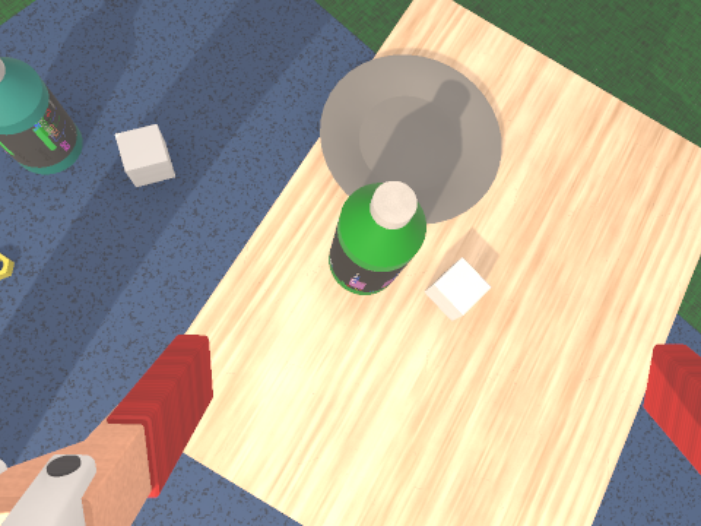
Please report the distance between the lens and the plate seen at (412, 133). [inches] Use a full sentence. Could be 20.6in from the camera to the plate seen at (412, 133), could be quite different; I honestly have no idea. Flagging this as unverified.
The distance from the camera to the plate seen at (412, 133) is 21.8in.
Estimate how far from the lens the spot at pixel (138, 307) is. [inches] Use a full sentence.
The scene depth at the spot at pixel (138, 307) is 19.2in.
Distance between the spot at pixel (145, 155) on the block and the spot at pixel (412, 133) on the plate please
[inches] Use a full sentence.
A straight line from the spot at pixel (145, 155) on the block to the spot at pixel (412, 133) on the plate would be 9.8in long.
